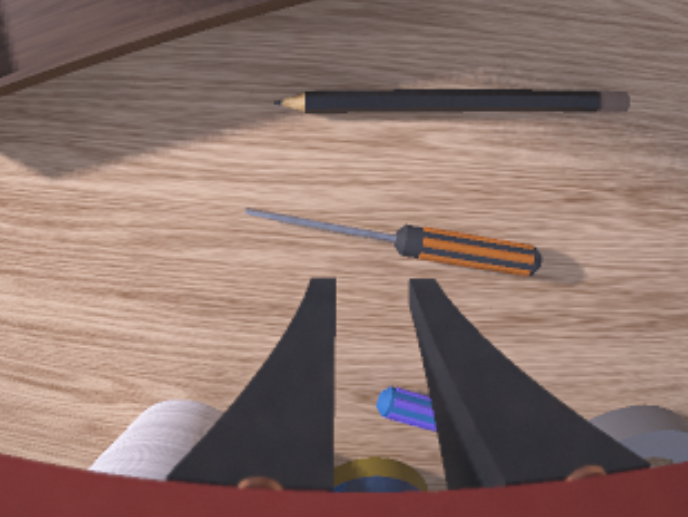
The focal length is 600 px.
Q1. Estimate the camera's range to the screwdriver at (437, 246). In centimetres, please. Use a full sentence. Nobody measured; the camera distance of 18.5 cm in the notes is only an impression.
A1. The range from the camera to the screwdriver at (437, 246) is 23.4 centimetres.

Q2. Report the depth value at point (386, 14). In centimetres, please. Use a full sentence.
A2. The z-distance from the camera to point (386, 14) is 21.7 centimetres.

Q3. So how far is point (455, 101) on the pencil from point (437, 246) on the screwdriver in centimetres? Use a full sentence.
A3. The 3D distance between point (455, 101) on the pencil and point (437, 246) on the screwdriver comes to 5.7 centimetres.

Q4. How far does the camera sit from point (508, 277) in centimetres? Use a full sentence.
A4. Seen from the camera, point (508, 277) lies at a depth of 25.4 centimetres.

